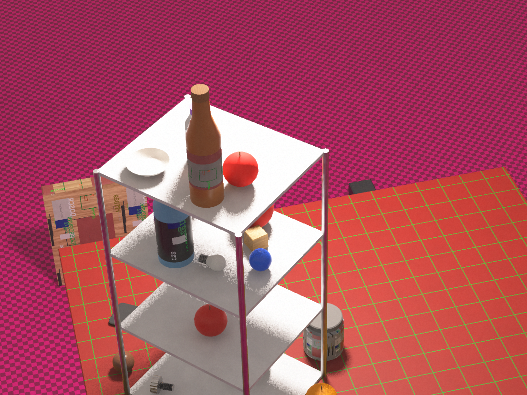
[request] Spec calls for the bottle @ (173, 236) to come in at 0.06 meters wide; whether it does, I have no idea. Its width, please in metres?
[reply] 0.07 meters
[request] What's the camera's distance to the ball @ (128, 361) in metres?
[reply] 2.74 meters
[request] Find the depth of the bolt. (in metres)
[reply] 2.7 meters
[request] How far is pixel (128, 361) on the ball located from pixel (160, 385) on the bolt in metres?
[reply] 0.09 meters
